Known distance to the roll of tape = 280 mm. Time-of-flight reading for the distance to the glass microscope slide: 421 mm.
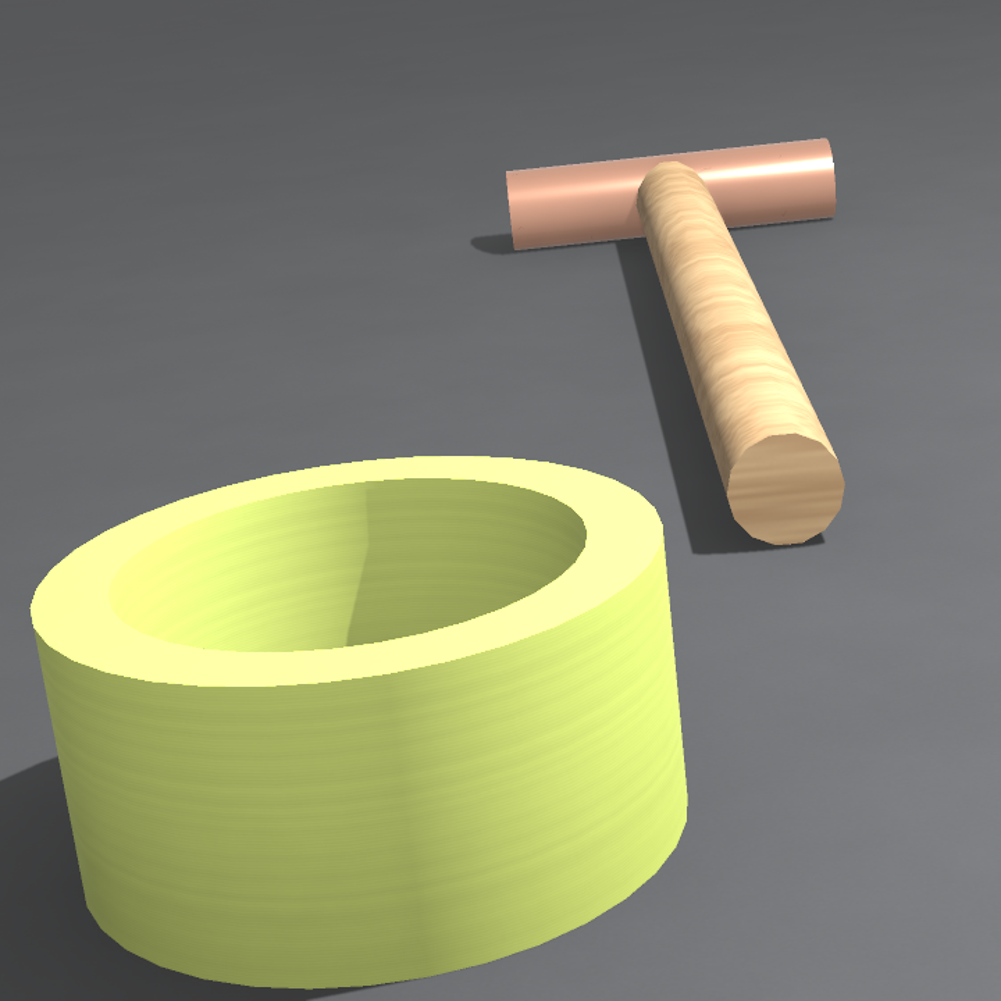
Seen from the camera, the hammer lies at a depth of 513 mm.
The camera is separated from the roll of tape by 280 mm.
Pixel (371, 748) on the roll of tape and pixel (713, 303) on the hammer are 251 mm apart.
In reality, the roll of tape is 83 mm wide.
